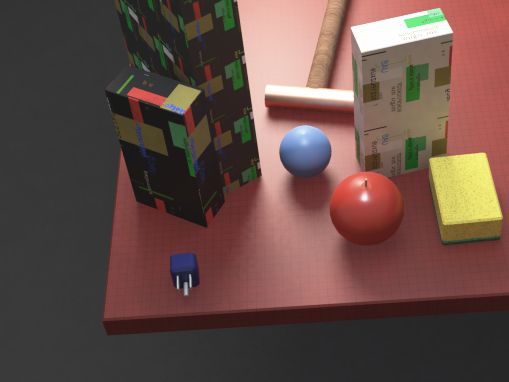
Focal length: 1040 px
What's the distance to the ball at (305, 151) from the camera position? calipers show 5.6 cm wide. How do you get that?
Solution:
True span = 5.6 cm (given)
Edges: (279, 151), (331, 151)
Span in pixels = 331 - 279 = 52 px
Distance from the camera = focal length * true span / span in pixels = 1040 * 5.6 / 52 = 112.0 cm
